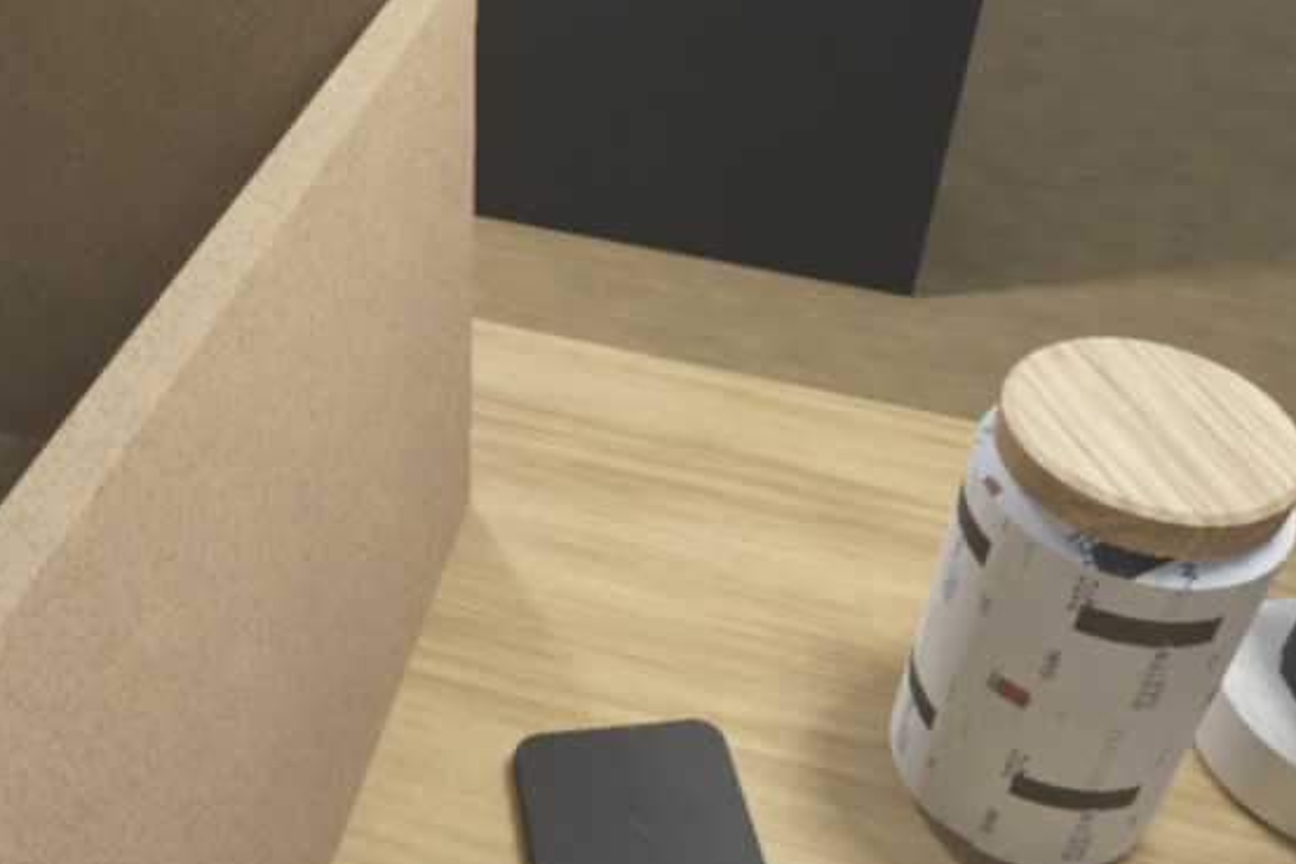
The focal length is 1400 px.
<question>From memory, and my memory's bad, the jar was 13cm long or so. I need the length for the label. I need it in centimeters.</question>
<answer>About 15.6 centimeters.</answer>
